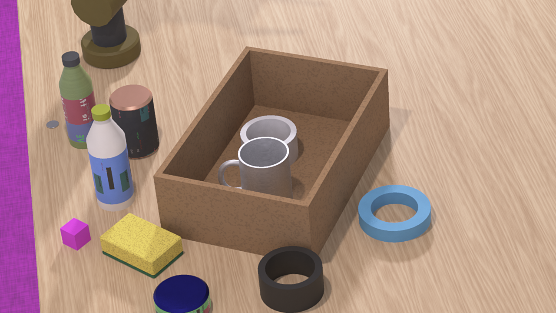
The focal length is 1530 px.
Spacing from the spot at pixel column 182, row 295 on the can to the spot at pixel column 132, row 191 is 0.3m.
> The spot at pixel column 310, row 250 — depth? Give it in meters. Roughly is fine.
about 2.4m
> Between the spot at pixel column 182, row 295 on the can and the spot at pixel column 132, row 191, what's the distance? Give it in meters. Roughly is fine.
0.3m
